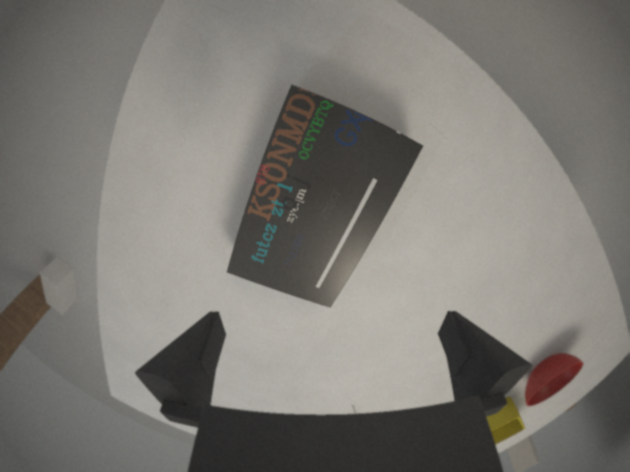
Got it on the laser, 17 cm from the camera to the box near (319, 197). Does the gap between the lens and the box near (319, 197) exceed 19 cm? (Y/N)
N.
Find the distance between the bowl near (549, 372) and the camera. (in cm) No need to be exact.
About 29 cm.
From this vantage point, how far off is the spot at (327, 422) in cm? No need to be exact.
About 6 cm.
